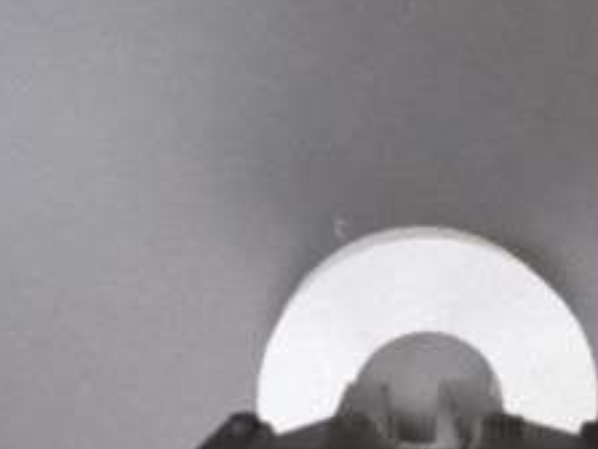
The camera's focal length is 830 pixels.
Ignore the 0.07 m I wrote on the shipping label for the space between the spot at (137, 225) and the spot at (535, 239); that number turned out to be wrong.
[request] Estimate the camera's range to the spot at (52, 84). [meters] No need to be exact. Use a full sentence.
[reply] The range from the camera to the spot at (52, 84) is 0.19 m.
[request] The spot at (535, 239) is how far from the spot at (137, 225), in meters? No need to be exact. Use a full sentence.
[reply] Measured point to point, the spot at (137, 225) and the spot at (535, 239) are 0.09 m apart.
